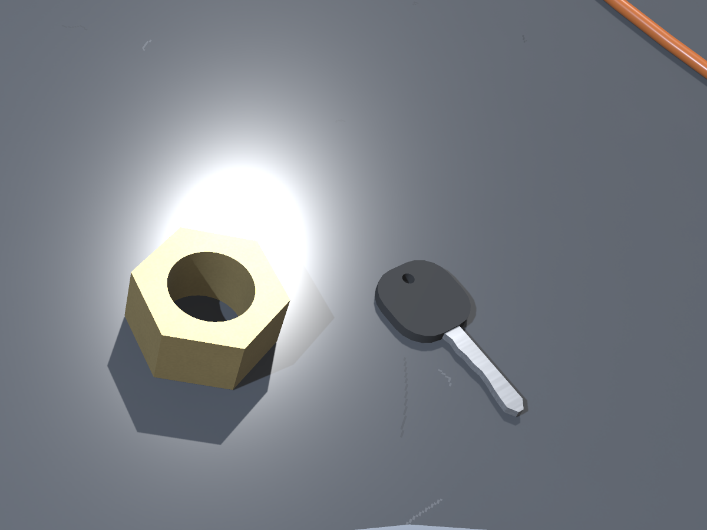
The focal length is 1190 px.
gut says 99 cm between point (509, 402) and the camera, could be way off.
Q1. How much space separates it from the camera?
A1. 35.1 cm.

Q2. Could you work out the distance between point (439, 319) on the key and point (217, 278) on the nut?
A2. 6.9 cm.

